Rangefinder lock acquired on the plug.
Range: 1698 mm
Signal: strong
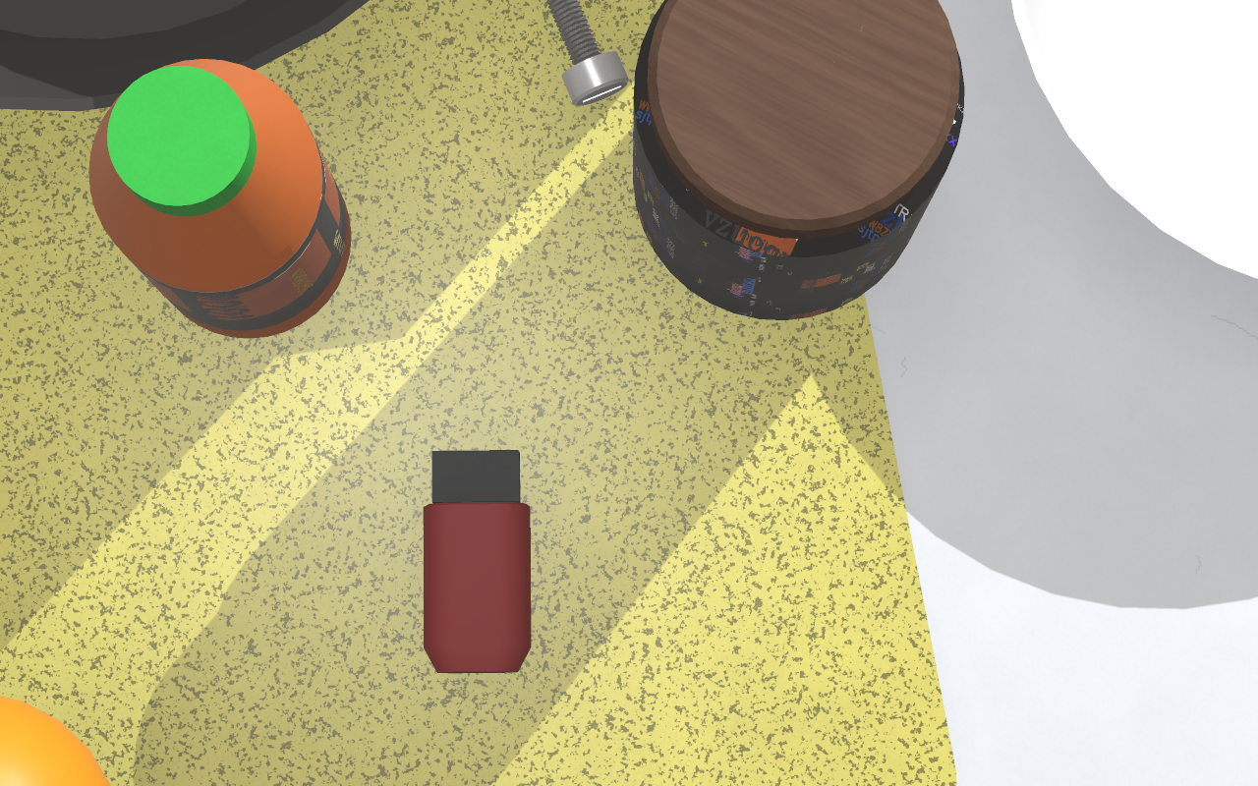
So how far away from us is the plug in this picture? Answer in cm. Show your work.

Depth ≈ 169.8 cm (from the question)
No estimate is needed, so the answer is 169.8 cm.
